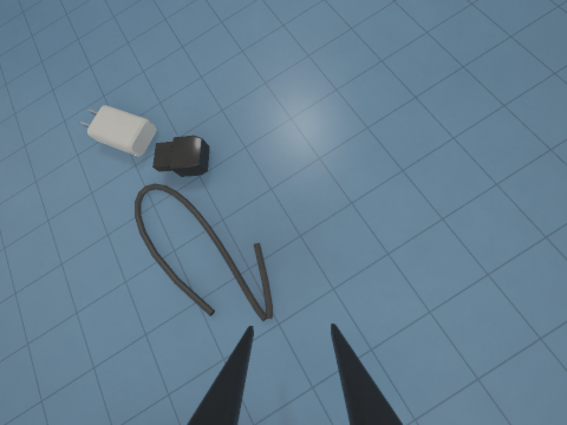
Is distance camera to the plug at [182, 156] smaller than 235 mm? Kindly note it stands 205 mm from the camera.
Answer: yes
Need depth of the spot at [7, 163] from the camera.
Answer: 257 mm
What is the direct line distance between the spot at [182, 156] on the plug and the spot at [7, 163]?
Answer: 156 mm
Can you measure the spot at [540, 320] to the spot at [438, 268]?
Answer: 51 mm
